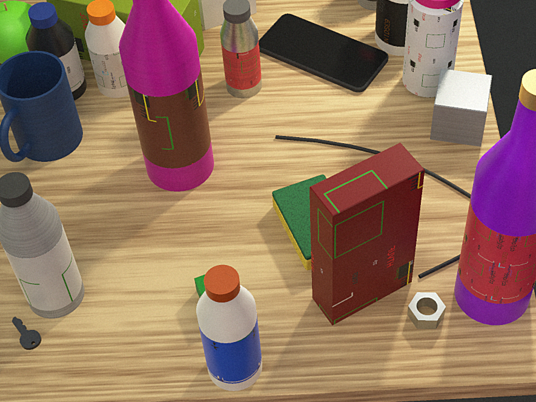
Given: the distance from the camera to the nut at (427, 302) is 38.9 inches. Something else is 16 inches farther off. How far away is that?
That would be 54.9 inches.
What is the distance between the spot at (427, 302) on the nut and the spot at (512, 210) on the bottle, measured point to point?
I get 7.4 inches.
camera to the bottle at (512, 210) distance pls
That's 32.9 inches.
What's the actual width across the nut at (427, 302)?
1.4 inches wide.
